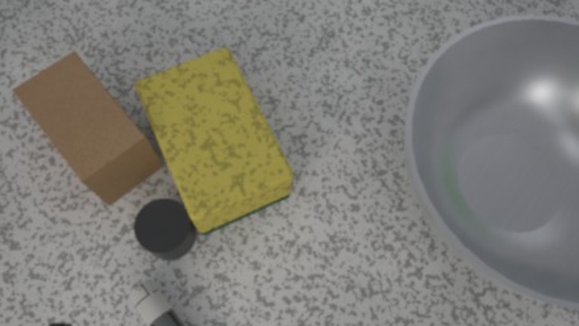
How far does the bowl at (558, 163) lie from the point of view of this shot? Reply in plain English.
28.1 centimetres from the camera.
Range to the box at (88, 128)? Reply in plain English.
Estimated at 23.2 centimetres.
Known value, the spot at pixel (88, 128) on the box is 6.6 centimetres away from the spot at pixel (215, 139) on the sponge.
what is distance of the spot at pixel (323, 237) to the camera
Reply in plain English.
The camera is 27.3 centimetres from the spot at pixel (323, 237).
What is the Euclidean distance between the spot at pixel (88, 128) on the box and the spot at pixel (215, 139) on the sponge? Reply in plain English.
6.6 centimetres
